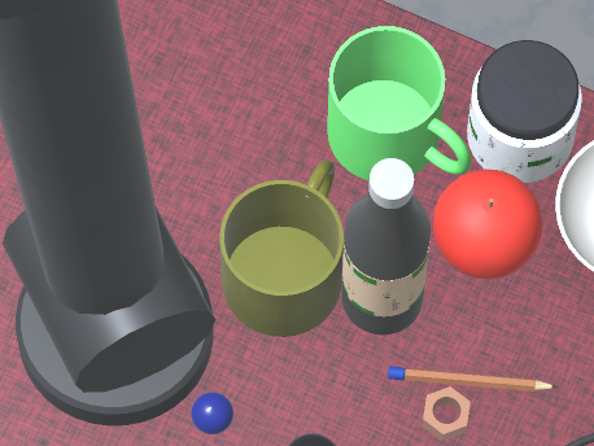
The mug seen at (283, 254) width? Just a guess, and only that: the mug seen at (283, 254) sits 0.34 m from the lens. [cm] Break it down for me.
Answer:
Depth ≈ 256.7 cm
Edges: (221, 248), (343, 248)
Size in pixels = 343 - 221 = 122 px
Focal length ≈ 3530 px
True size = depth · size in pixels / focal length = 256.7 · 122 / 3530 = 8.9 cm
